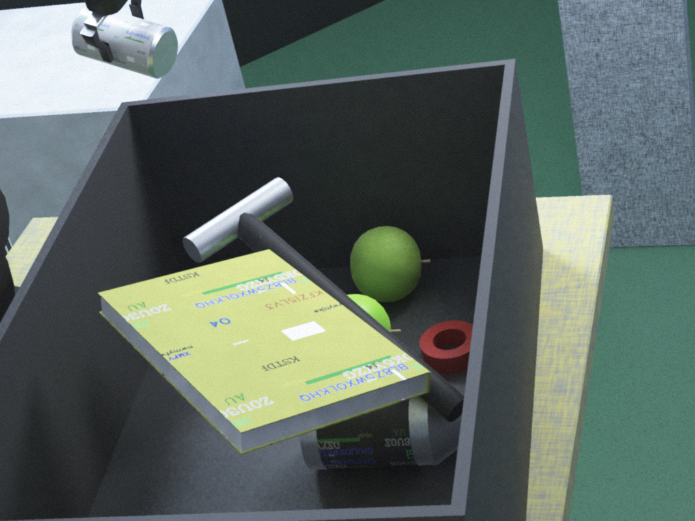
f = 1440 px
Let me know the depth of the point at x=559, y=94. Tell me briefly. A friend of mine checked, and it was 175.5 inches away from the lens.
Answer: The depth of the point at x=559, y=94 is 175.5 inches.
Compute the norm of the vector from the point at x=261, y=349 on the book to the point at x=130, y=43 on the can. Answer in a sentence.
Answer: From the point at x=261, y=349 on the book to the point at x=130, y=43 on the can it is 37.8 inches.
